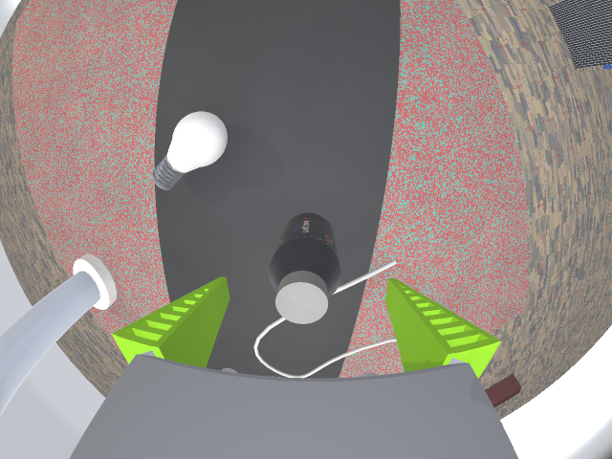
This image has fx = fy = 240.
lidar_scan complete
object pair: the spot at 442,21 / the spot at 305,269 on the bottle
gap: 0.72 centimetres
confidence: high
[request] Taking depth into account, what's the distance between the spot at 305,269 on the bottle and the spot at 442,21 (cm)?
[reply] It looks closer to 27.6 centimetres, so I'd double-check that 0.72 centimetres.
